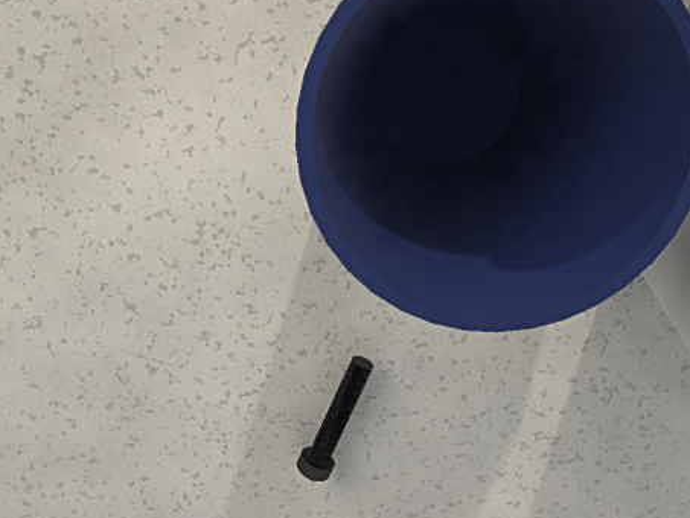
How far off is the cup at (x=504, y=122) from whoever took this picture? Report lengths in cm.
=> approx. 22.5 cm
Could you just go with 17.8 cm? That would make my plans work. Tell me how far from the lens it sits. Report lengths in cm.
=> approx. 22.5 cm
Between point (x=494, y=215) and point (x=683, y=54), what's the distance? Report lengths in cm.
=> approx. 6.7 cm
